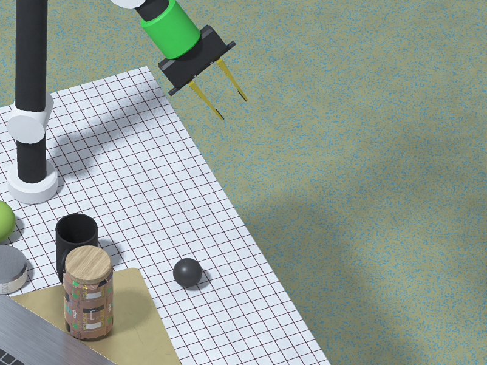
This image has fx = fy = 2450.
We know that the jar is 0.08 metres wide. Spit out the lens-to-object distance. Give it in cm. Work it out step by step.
True size = 8.0 cm (from the question)
Edge pixels: (64, 292), (113, 292)
Apparent size = 113 - 64 = 49 px
Distance = focal length * true size / apparent size = 2450 * 8.0 / 49 = 400.0 cm
